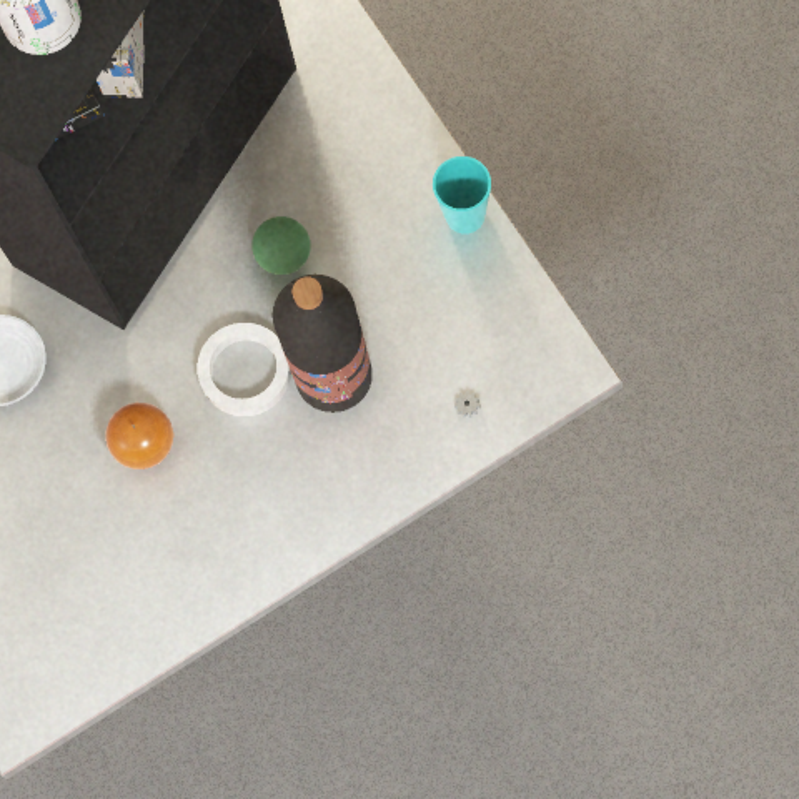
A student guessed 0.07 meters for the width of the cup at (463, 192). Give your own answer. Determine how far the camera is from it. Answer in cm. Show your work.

Physical size ≈ 6.2 cm
Edge pixels: (435, 194), (488, 194)
Apparent size = 488 - 435 = 53 px
Focal length ≈ 2590 px
Depth = focal length * physical size / apparent size = 2590 * 6.2 / 53 = 303.0 cm
